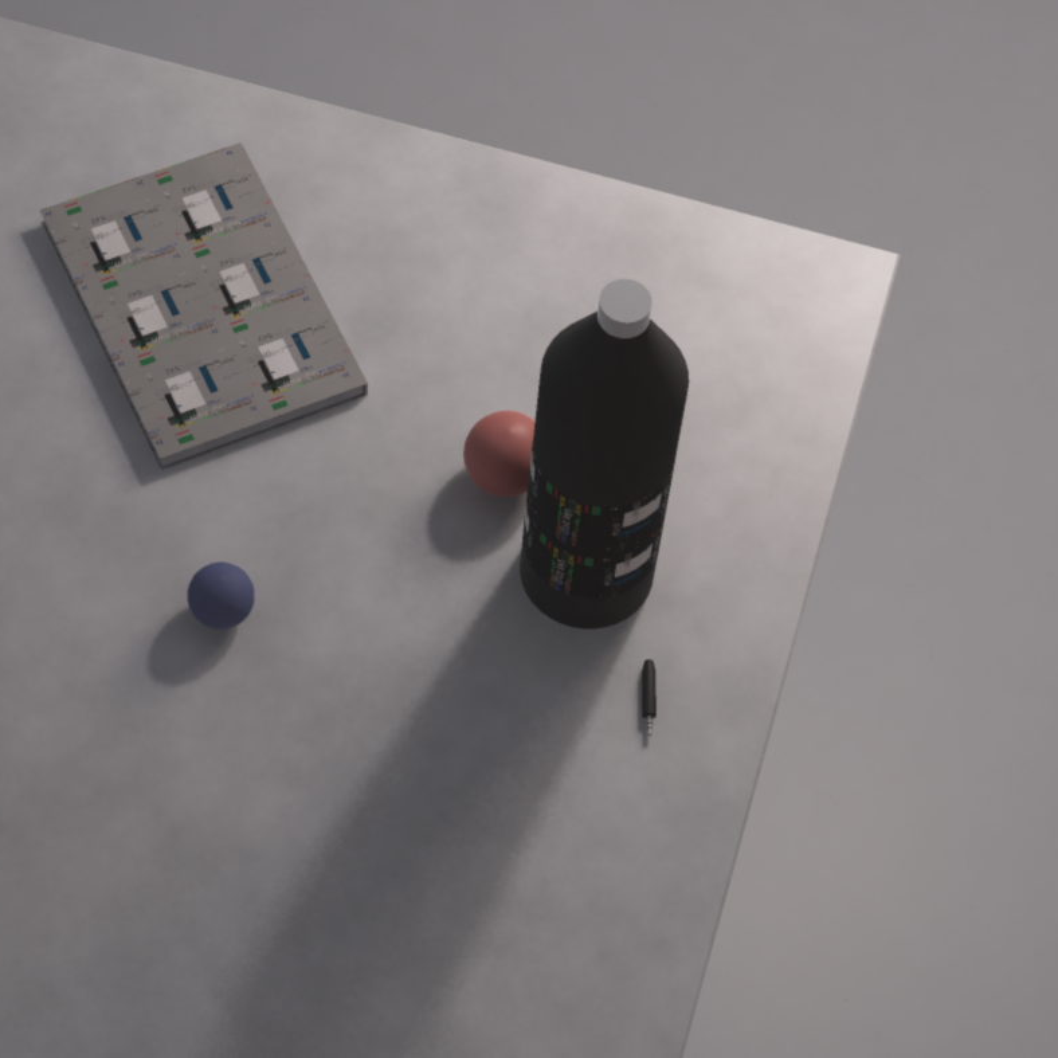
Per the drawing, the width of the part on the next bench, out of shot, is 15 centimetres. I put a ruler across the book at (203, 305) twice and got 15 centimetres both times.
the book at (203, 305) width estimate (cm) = 15
